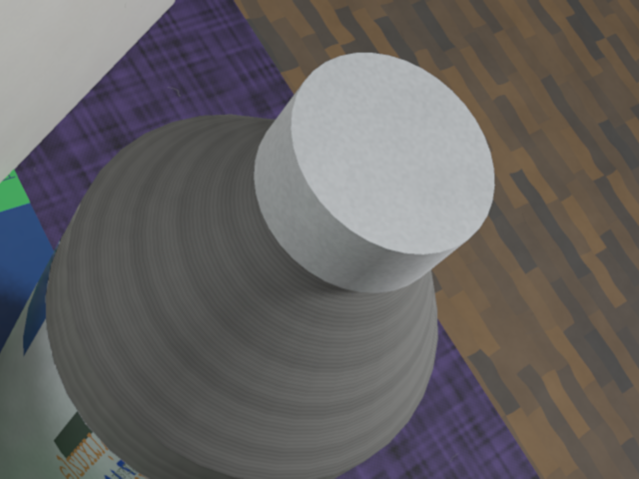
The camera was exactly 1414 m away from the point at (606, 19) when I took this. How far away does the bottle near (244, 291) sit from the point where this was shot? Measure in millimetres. About 155 millimetres.
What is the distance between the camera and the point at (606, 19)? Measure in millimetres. 1414 m can't be right. It looks like about 1414 millimetres.
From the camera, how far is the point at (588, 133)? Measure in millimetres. About 1311 millimetres.
